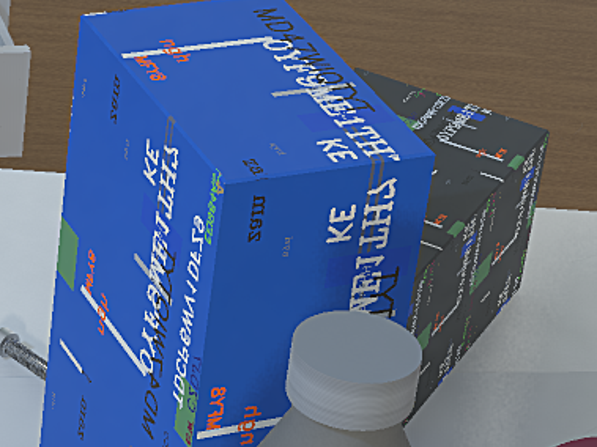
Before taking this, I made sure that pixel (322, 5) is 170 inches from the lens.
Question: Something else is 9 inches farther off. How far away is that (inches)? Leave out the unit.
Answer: 179

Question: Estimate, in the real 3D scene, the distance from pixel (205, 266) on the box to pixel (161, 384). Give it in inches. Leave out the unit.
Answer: 2.8

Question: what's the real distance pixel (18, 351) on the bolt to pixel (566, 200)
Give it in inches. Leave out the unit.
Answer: 103.9

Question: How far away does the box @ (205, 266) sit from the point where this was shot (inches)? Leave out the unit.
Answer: 41.5

